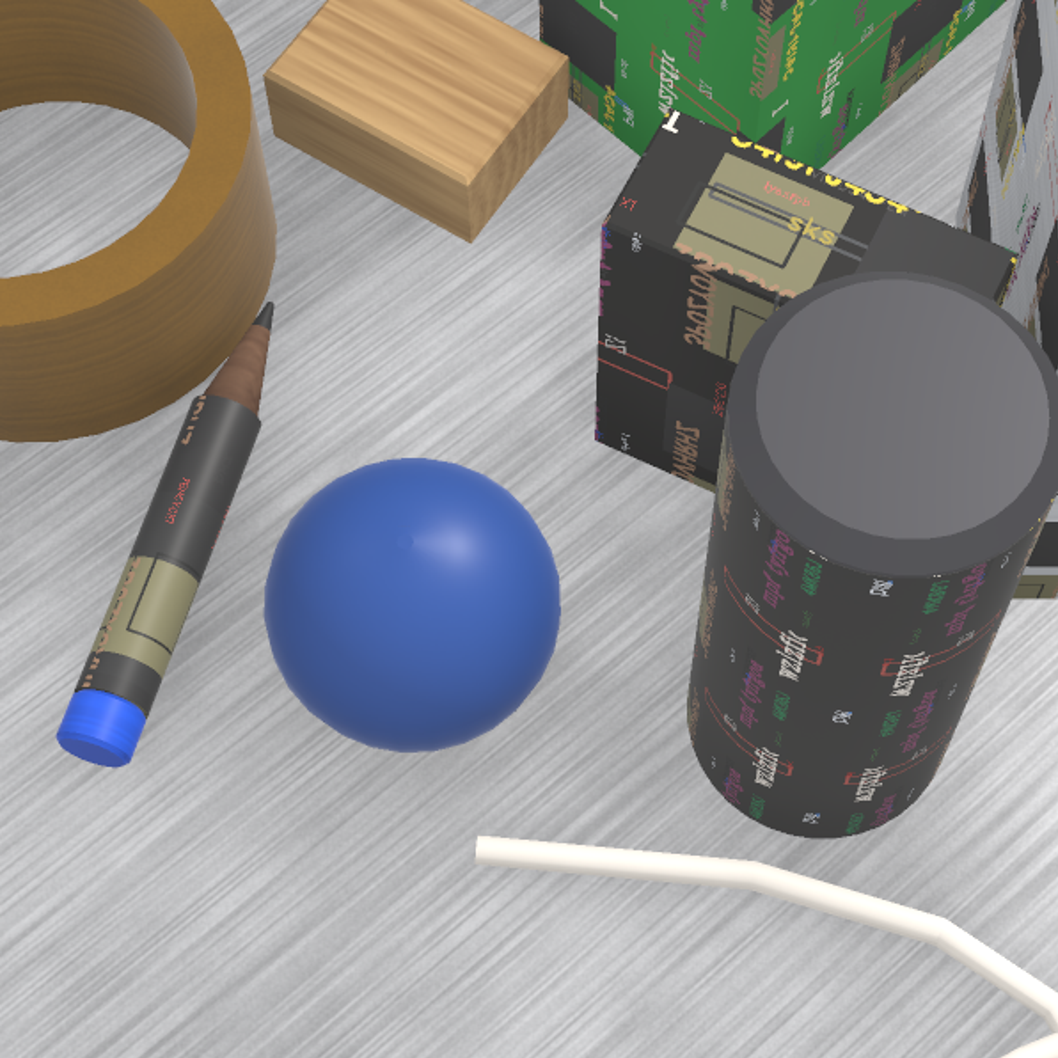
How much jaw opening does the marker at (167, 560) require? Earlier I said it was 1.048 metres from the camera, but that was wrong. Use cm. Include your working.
Depth ≈ 47.7 cm
Opposite edges: (146, 518), (214, 545)
Span in pixels = √((214 - 146)² + (545 - 518)²) = 73 px
Focal length ≈ 2370 px
Actual span = depth · span in pixels / focal length = 47.7 · 73 / 2370 = 1.5 cm
